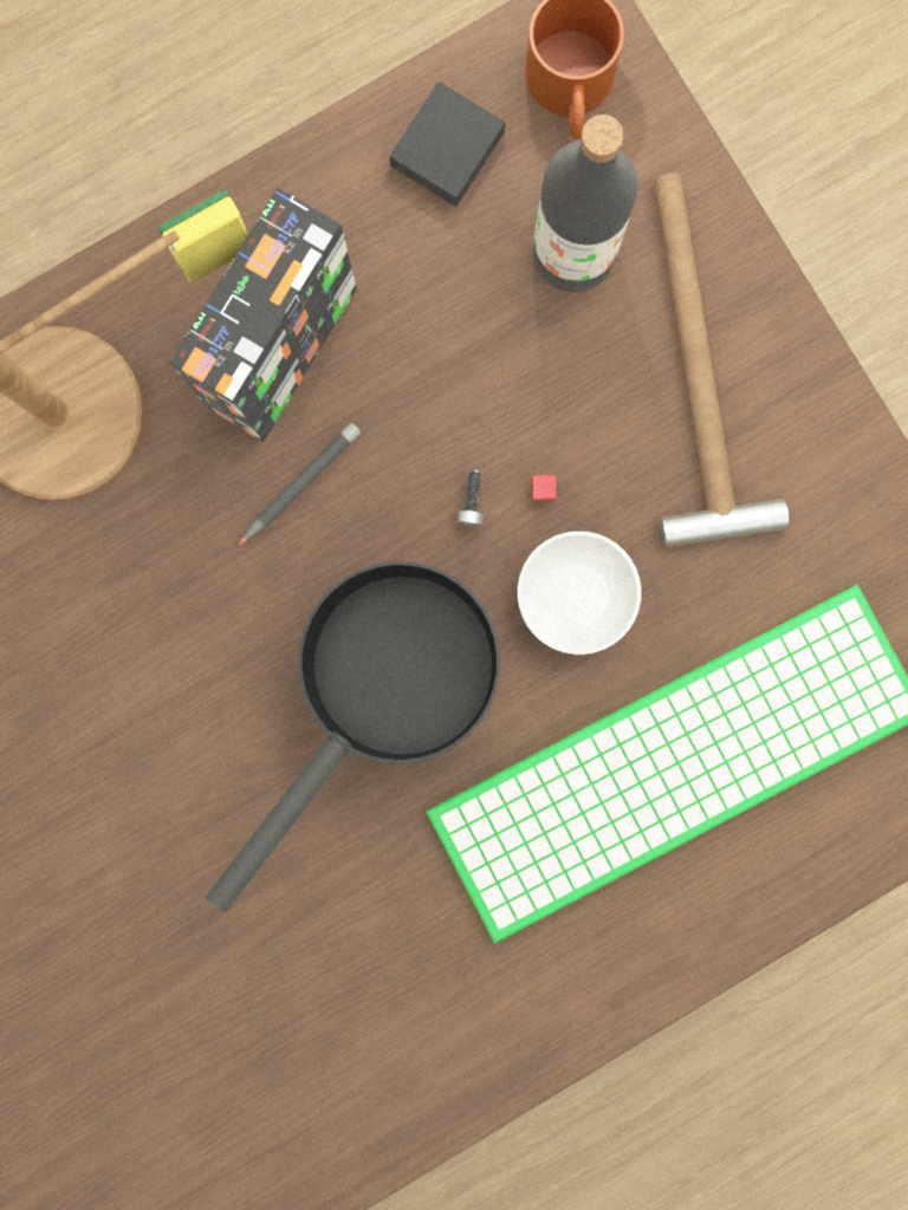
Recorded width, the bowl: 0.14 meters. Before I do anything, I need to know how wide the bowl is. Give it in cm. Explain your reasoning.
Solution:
Actual size ≈ 14.0 cm, as given
So the width is 14.0 cm.
